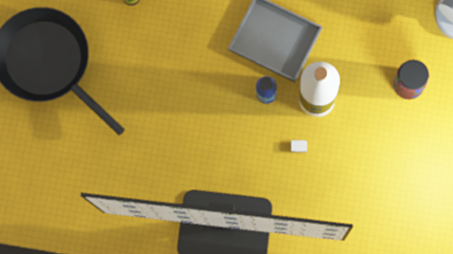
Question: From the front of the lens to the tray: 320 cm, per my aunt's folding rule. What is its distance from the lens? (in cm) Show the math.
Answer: Distance: about 320.0 cm (as stated)
Answer: 320.0 cm
